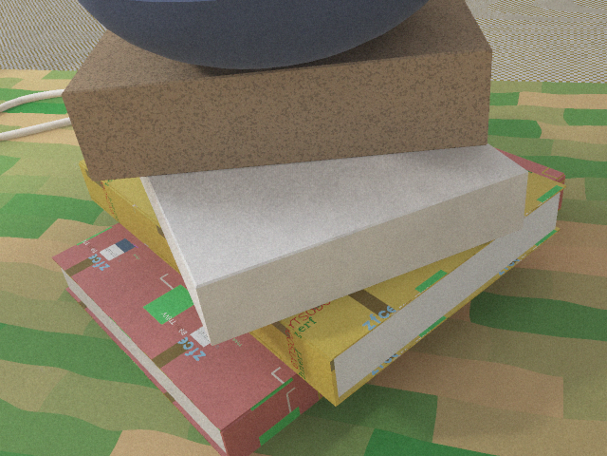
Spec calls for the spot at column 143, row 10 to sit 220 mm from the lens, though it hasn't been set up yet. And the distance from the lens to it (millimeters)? 239
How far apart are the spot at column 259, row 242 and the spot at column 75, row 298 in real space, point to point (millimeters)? 169
